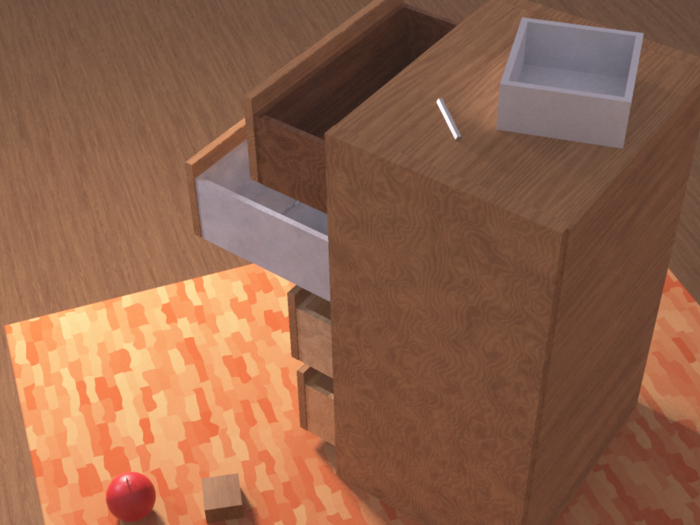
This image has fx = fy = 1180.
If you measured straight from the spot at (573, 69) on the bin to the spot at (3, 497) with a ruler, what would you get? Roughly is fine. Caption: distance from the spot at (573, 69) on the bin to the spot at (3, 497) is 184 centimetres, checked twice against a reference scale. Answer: That's given as 184 centimetres.
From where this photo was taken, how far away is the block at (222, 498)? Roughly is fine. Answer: Depth: 159 centimetres.
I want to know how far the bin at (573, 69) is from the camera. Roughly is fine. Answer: The depth is 133 centimetres.
